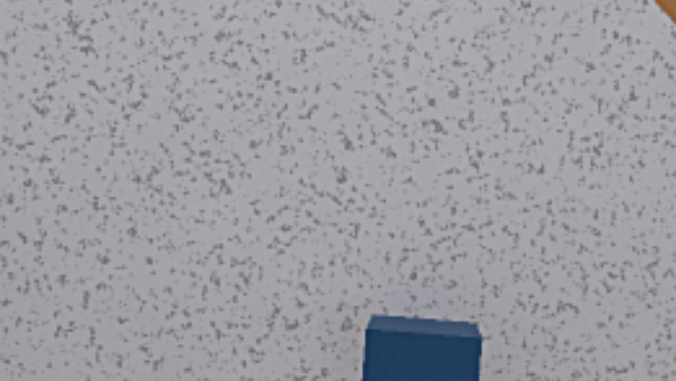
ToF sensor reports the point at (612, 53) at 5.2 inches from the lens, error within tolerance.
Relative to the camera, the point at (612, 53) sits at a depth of 5.2 inches.
